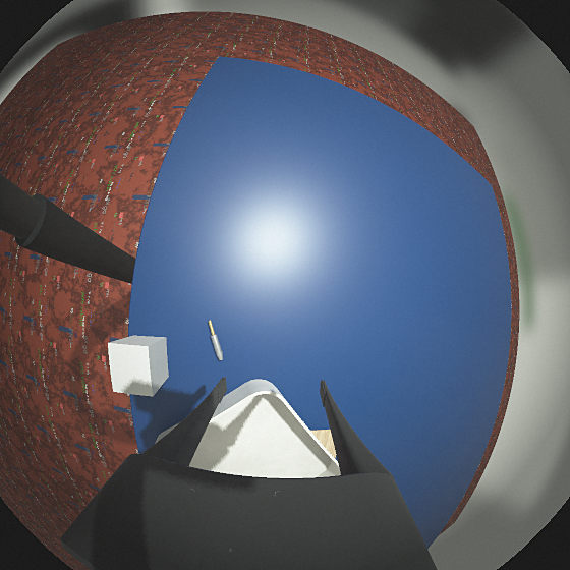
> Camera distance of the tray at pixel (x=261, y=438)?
Approximately 24.9 centimetres.
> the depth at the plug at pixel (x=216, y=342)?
24.7 centimetres.
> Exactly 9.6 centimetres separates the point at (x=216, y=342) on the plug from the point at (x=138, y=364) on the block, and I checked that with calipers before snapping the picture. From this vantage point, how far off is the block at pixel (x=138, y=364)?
It's 16.3 centimetres away.
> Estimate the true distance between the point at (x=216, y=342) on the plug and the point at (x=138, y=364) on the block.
That's given as 9.6 centimetres.
